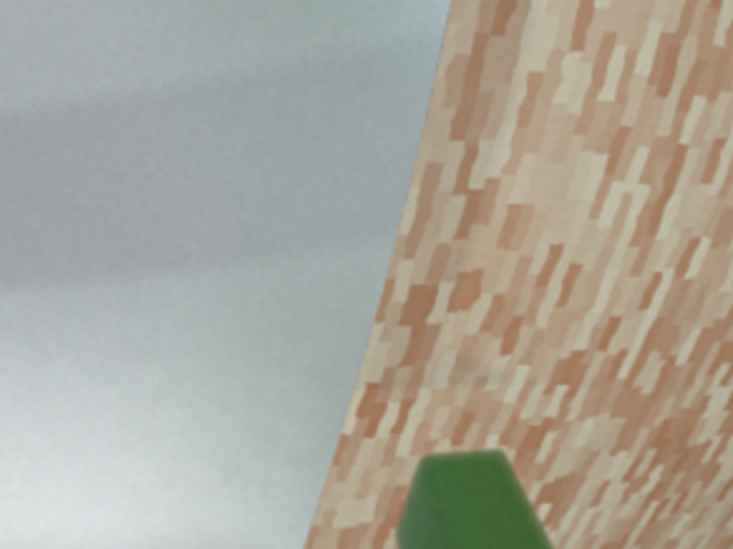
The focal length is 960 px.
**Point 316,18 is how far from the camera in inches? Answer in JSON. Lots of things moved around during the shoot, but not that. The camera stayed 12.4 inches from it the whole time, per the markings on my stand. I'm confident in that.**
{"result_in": 12.4}

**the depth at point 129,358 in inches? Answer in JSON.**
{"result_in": 15}

